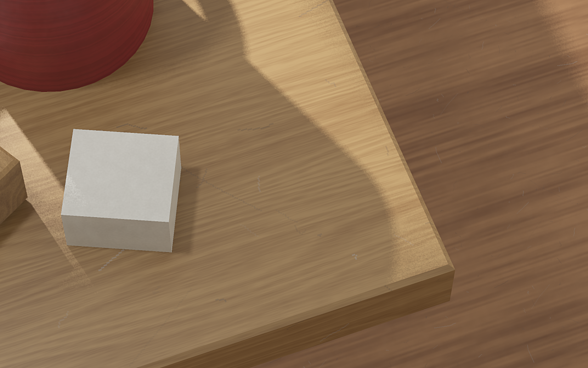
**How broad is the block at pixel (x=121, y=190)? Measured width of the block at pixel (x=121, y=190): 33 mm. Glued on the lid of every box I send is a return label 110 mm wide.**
33 mm wide.

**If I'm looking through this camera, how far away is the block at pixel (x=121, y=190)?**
The depth is 583 mm.

